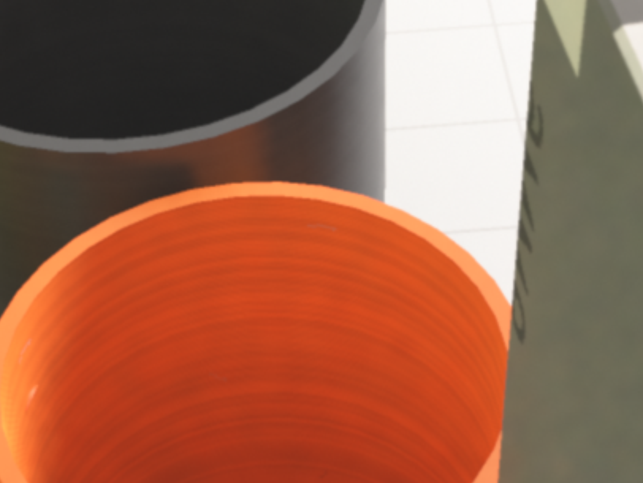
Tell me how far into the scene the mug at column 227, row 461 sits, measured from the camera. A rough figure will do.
The mug at column 227, row 461 has a depth from the camera of 0.34m.
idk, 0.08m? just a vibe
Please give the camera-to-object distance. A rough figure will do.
Relative to the camera, the mug at column 227, row 461 sits at a depth of 0.34m.
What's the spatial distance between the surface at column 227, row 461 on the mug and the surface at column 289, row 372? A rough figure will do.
The distance from the surface at column 227, row 461 on the mug to the surface at column 289, row 372 is 0.03m.
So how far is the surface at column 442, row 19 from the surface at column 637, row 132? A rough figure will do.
A string stretched from the surface at column 442, row 19 to the surface at column 637, row 132 would measure 0.32m.
